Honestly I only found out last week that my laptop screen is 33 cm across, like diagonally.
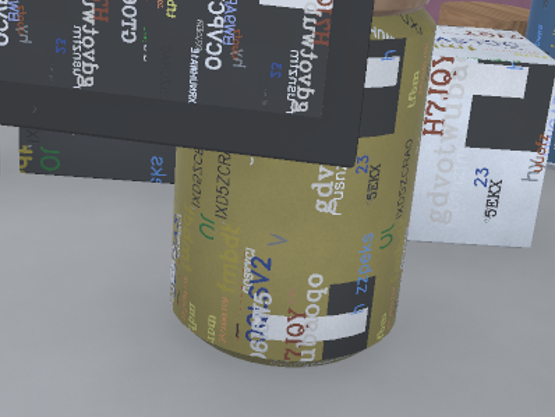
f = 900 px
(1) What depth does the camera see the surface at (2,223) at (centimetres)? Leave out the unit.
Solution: 35
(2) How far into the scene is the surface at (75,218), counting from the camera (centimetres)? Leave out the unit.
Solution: 36
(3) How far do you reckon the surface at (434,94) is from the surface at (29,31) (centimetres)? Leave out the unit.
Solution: 17.5
